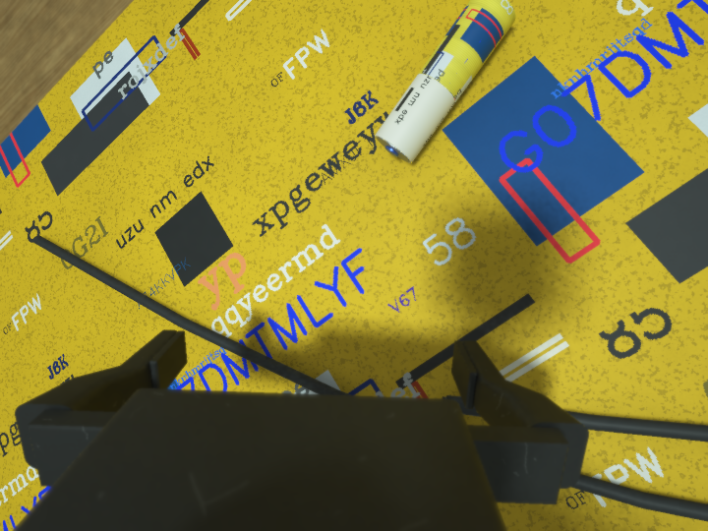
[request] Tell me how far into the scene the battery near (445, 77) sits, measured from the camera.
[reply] The depth of the battery near (445, 77) is 6.1 inches.
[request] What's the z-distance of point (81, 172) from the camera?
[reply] The camera sees point (81, 172) at a depth of 9.3 inches.
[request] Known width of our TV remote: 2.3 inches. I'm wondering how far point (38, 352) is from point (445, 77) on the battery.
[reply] As the crow flies, point (445, 77) on the battery to point (38, 352) is 9.9 inches.
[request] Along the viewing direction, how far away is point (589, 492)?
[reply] Seen from the camera, point (589, 492) lies at a depth of 5.6 inches.
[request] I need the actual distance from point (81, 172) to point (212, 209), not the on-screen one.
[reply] The straight-line distance between point (81, 172) and point (212, 209) is 3.6 inches.
